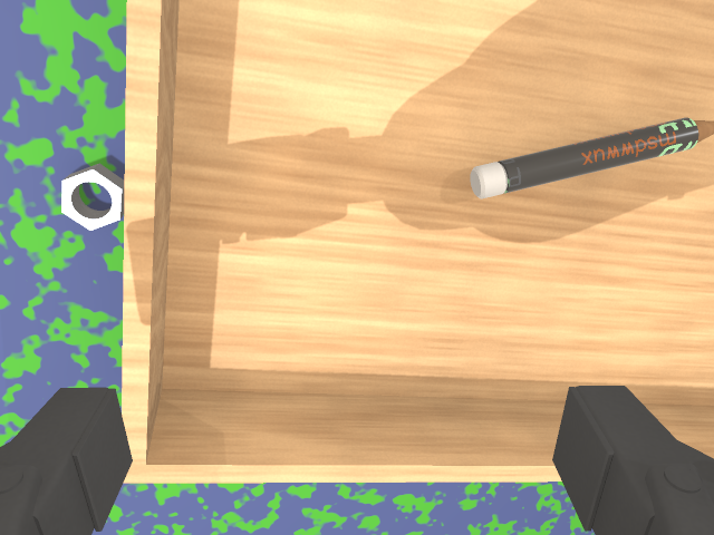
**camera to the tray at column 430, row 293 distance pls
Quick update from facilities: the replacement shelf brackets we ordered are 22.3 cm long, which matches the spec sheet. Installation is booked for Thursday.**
around 19.4 cm

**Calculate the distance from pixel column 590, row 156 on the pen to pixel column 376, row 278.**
around 7.8 cm

